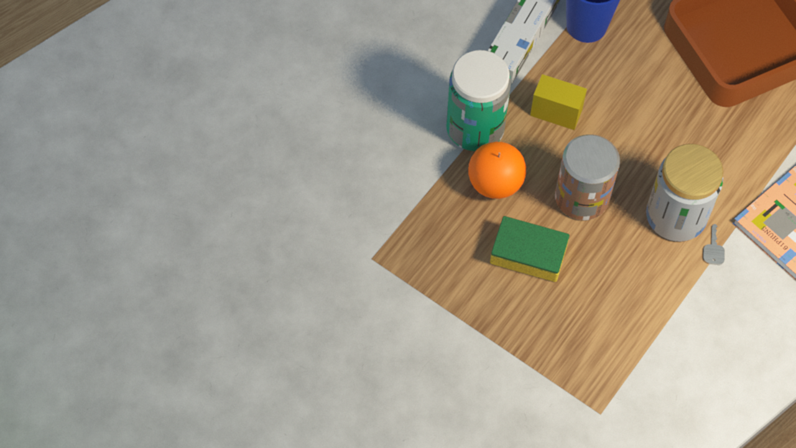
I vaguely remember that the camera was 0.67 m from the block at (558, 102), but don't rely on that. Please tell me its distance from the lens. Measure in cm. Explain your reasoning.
Physical size ≈ 7.0 cm
Edge pixels: (533, 94), (582, 110)
Size in pixels = √((582 - 533)² + (110 - 94)²) = 52 px
Focal length ≈ 1480 px
Distance = focal length · physical size / size in pixels = 1480 · 7.0 / 52 = 199.2 cm
